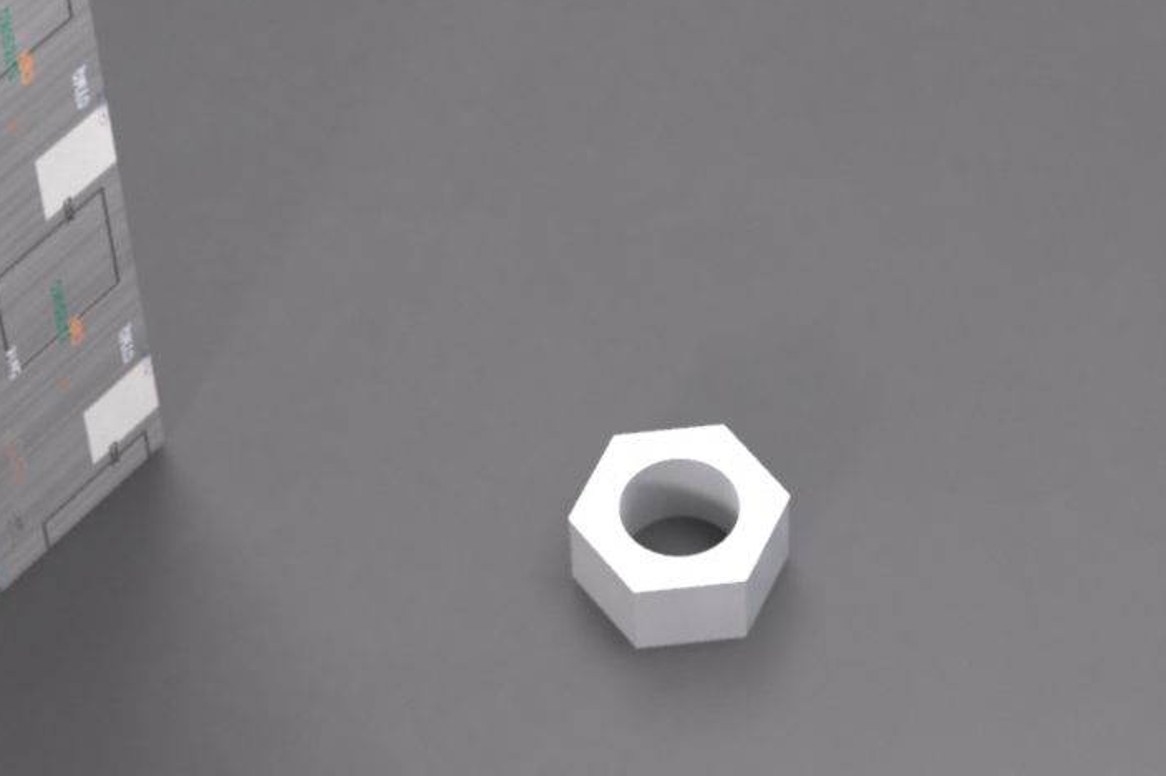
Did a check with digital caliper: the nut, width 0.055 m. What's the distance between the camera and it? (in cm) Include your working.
True span = 5.5 cm (given)
Endpoints: (571, 547), (788, 526)
Apparent span = sqrt((788 - 571)^2 + (547 - 526)^2) = 218 px
Focal length ≈ 4500 px
Depth = focal length * true span / apparent span = 4500 * 5.5 / 218 = 113.5 cm
